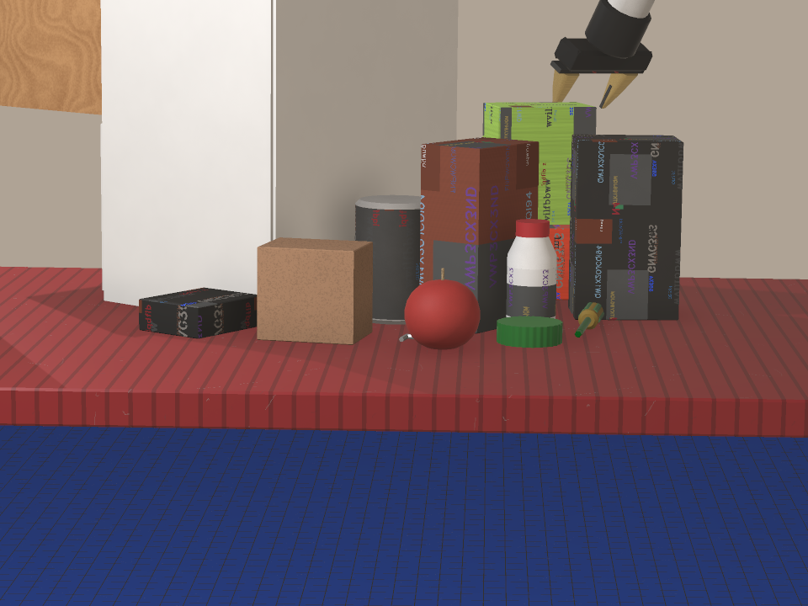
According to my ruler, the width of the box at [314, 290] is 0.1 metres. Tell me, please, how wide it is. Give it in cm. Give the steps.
Actual size = 10.0 cm (as stated)
Answer: 10.0 cm
